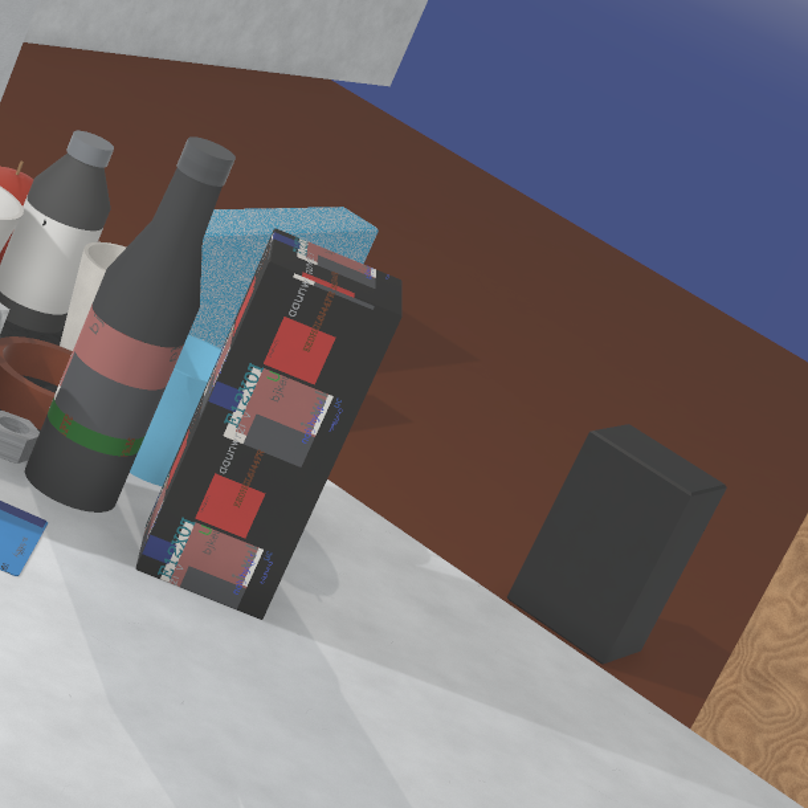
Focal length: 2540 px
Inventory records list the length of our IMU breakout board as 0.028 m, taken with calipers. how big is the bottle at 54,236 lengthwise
0.14 m.

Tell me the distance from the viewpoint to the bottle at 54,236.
1.74 m.

